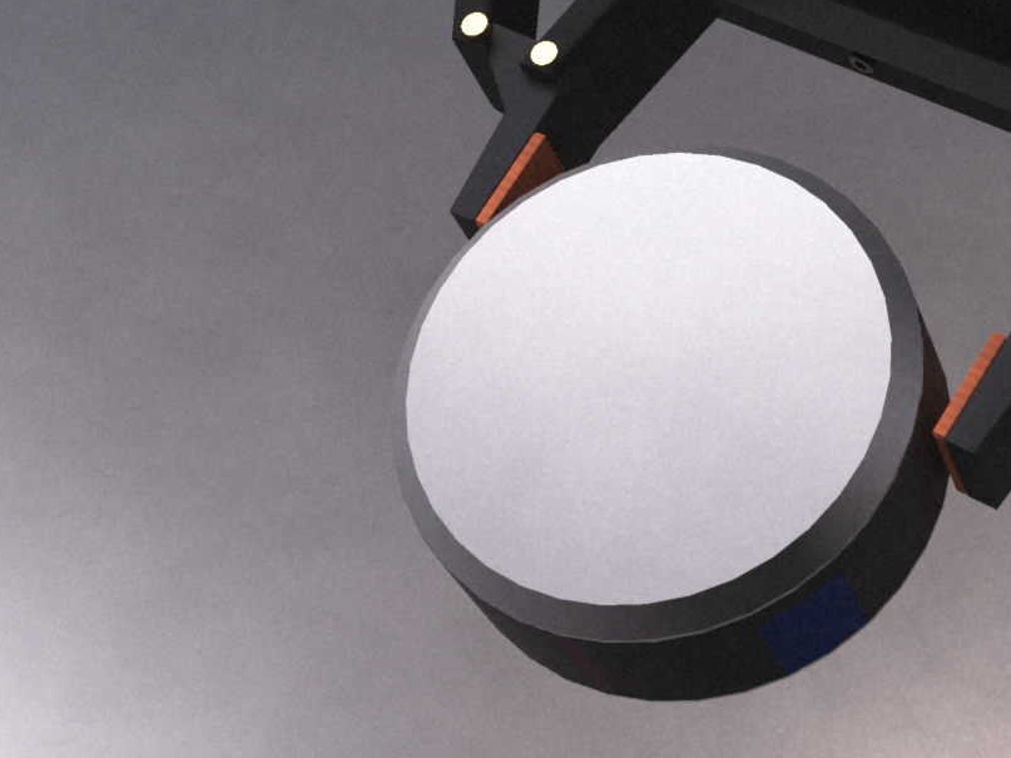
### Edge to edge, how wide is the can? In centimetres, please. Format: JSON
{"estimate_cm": 8.3}

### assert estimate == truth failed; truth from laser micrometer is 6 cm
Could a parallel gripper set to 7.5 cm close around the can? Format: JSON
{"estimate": true}

